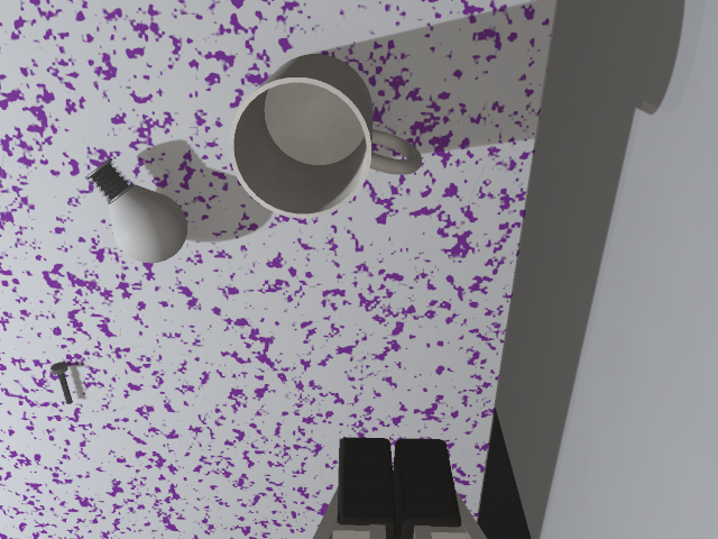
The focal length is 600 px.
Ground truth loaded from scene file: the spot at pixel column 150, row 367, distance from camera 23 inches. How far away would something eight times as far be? 184 inches
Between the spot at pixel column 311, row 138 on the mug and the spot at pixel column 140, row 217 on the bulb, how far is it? about 5.7 inches
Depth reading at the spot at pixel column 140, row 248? about 18.3 inches
